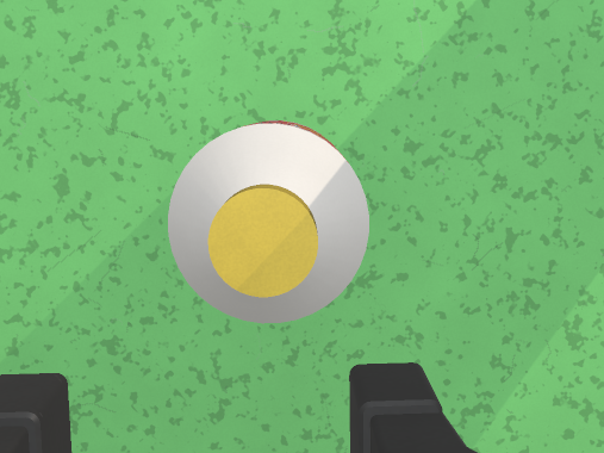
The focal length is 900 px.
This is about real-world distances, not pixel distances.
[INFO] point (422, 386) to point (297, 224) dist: 14 centimeters.
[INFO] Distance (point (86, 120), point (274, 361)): 13 centimeters.
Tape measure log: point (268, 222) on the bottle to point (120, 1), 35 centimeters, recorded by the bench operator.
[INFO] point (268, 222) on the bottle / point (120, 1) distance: 35 centimeters.
